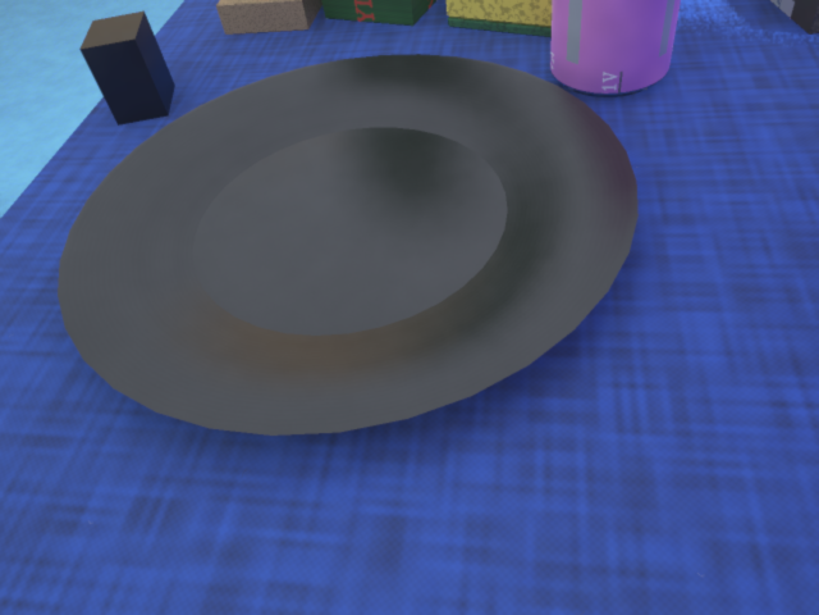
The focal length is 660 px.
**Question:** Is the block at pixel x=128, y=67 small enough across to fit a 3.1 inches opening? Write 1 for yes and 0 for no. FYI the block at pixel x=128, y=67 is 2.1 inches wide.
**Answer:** 1

